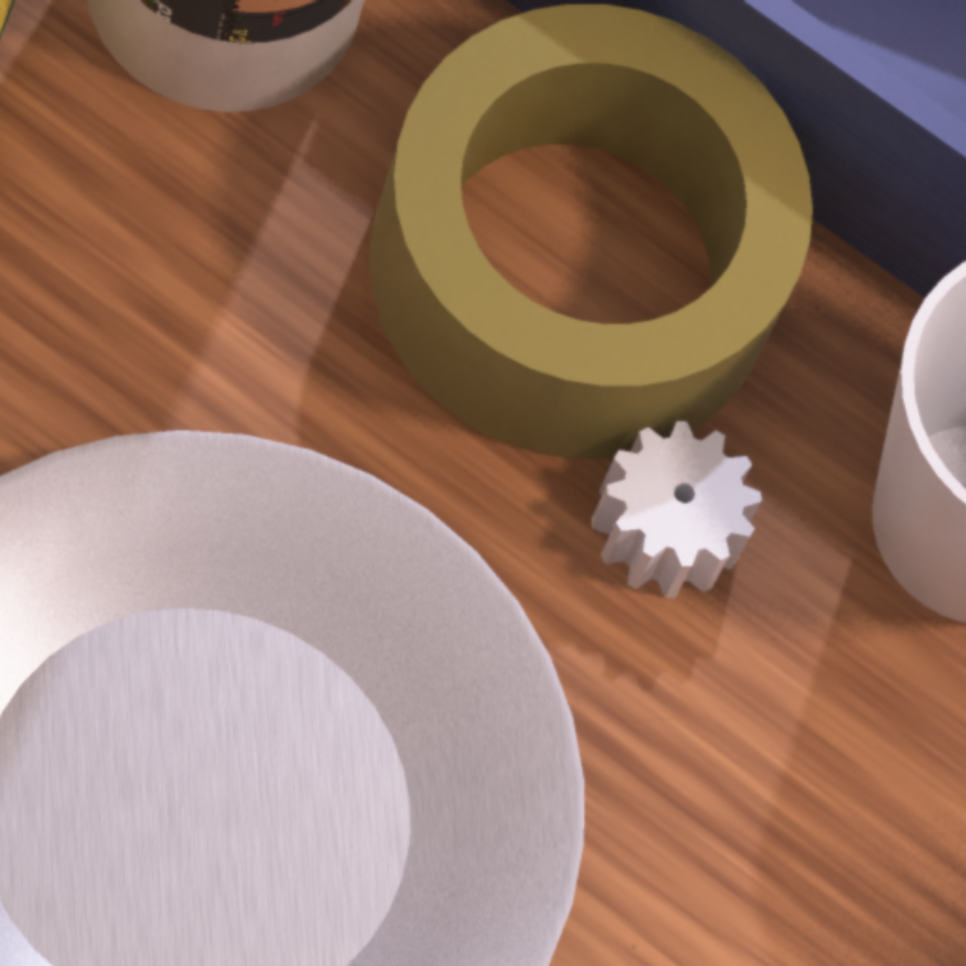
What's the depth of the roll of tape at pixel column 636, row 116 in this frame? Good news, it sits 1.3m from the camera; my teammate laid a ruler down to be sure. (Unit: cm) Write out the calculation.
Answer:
Depth ~ 130.0 cm (from the question)
Answer: 130.0 cm
